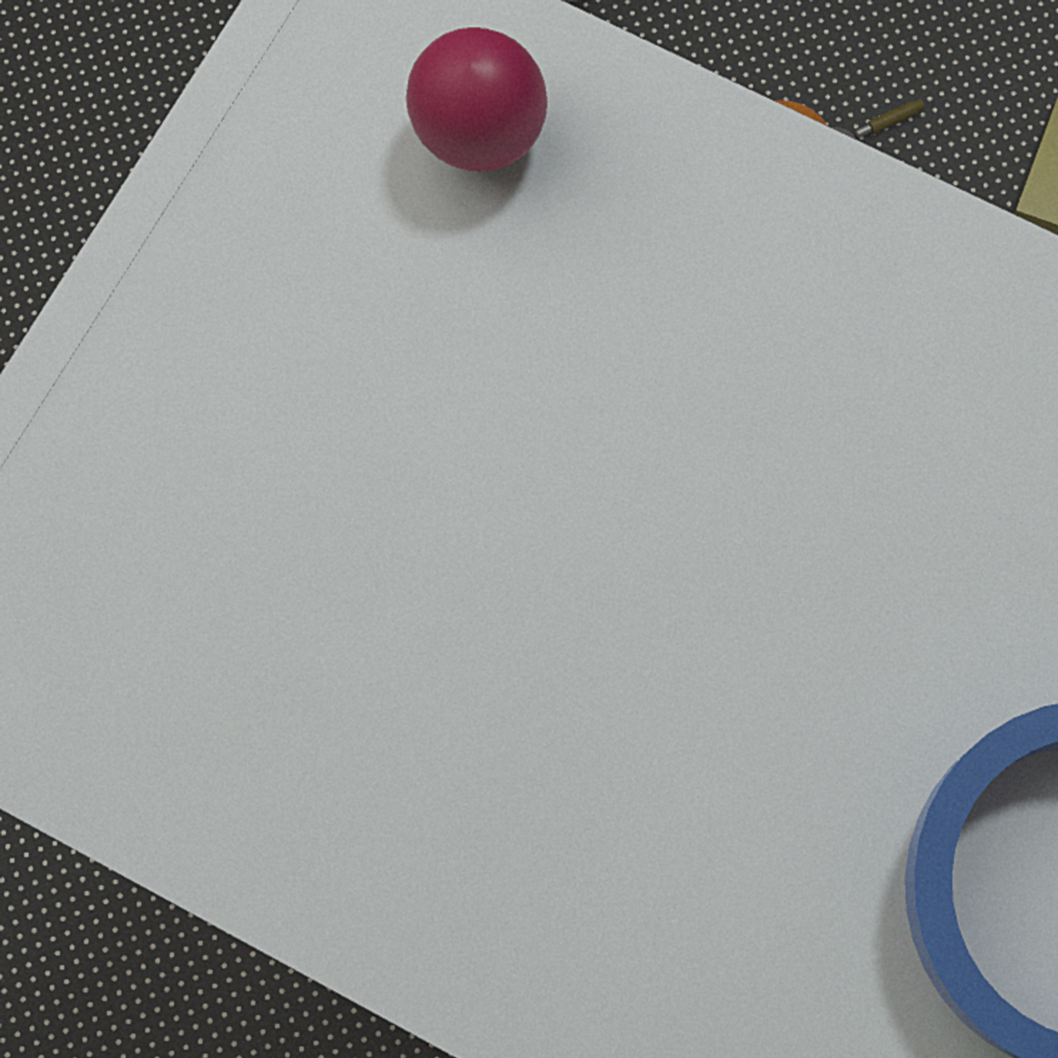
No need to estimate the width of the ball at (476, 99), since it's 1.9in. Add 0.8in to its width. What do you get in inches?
2.7
